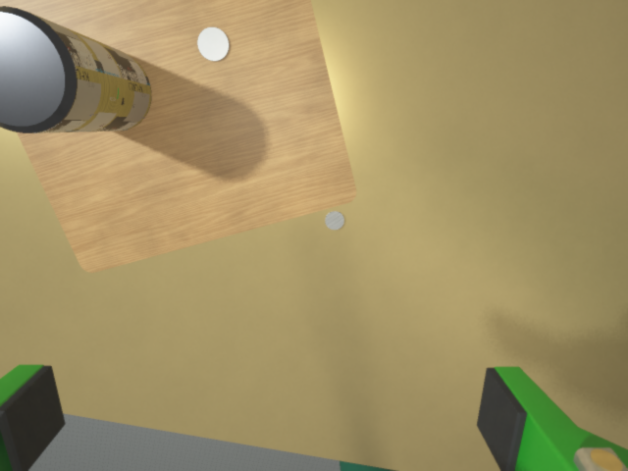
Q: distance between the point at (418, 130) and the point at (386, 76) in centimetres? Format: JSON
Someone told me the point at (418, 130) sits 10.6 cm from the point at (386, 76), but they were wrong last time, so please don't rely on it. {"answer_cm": 5.5}
